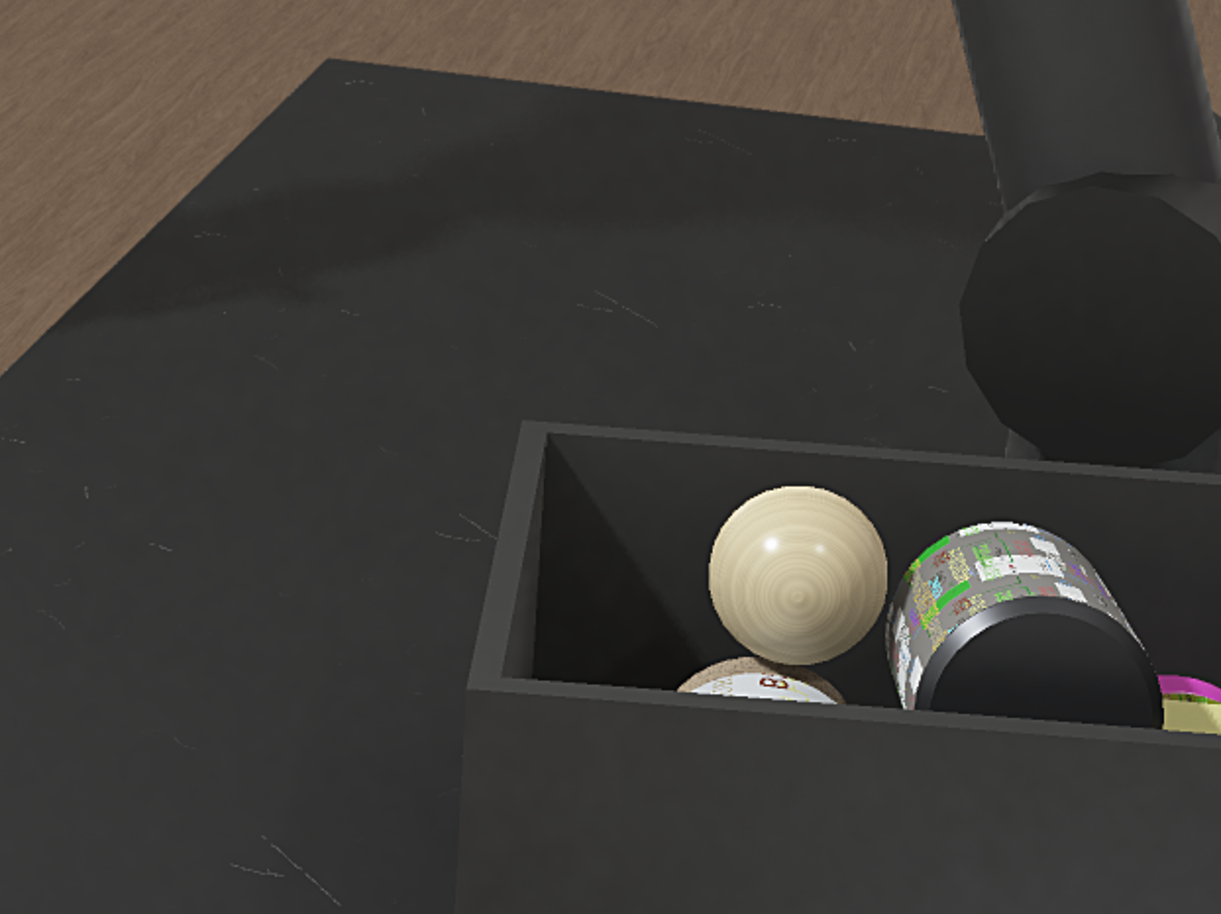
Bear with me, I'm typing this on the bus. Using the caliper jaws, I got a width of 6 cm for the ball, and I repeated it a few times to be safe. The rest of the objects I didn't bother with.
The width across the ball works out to 6 cm.
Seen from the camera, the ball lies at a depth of 116 cm.
